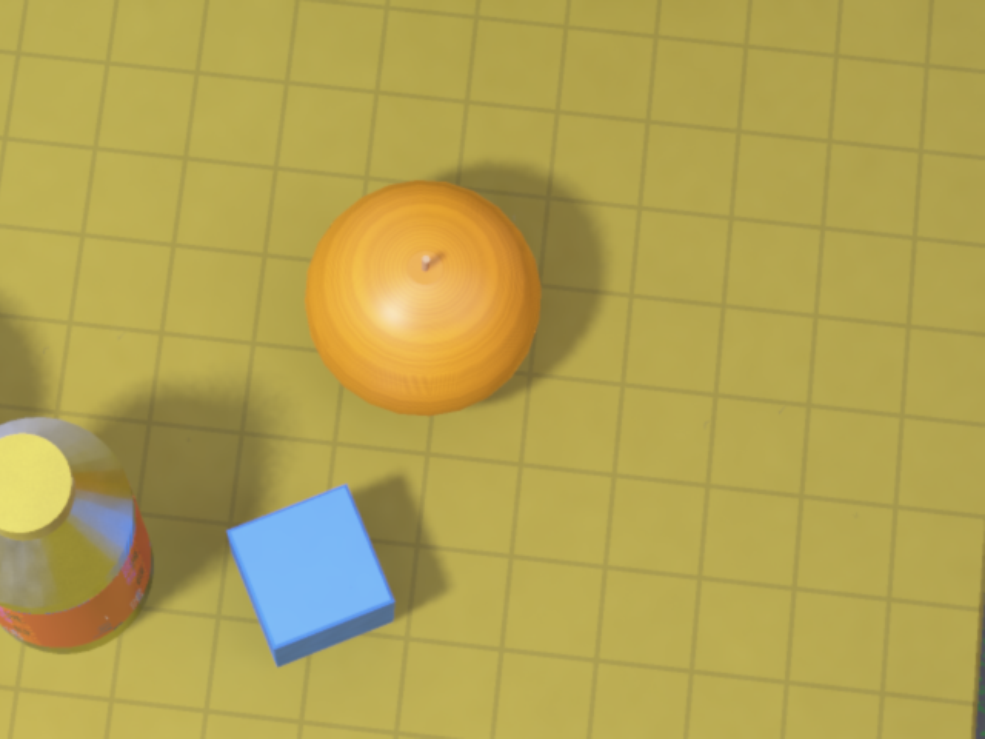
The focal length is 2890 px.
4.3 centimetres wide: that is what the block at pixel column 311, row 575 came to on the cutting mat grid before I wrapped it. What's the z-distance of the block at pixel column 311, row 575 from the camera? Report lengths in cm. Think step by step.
Actual span = 4.3 cm (your figure)
Edges: (251, 599), (373, 550)
Span in the image = √((373 − 251)² + (599 − 550)²) = 131 px
Depth = focal length × actual span ÷ span in the image = 2890 × 4.3 ÷ 131 = 94.9 cm
